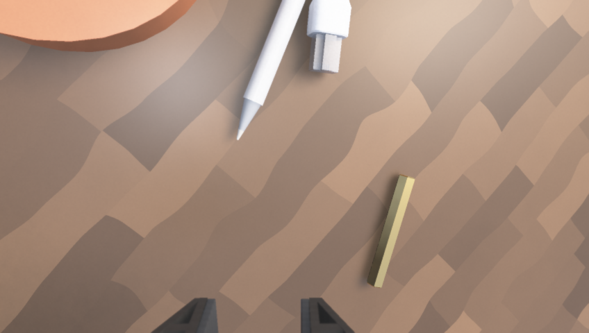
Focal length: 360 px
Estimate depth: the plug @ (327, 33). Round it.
15 cm
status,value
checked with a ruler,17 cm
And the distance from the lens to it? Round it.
17 cm
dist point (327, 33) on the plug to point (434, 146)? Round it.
10 cm
